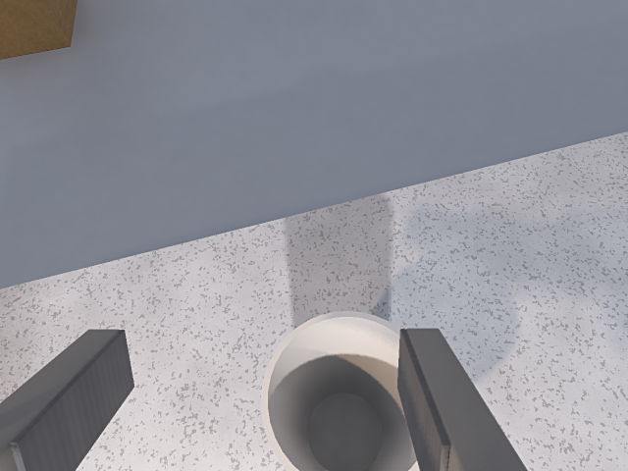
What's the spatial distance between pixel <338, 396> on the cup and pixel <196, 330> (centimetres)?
about 11.7 centimetres
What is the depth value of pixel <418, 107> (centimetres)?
about 178.2 centimetres
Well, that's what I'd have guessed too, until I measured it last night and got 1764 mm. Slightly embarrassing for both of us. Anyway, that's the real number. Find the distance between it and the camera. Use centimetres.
176.4 centimetres
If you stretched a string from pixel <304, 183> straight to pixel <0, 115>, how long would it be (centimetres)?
about 154.6 centimetres
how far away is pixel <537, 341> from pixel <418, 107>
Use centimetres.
about 165.4 centimetres
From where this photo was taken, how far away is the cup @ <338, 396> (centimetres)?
about 25.9 centimetres
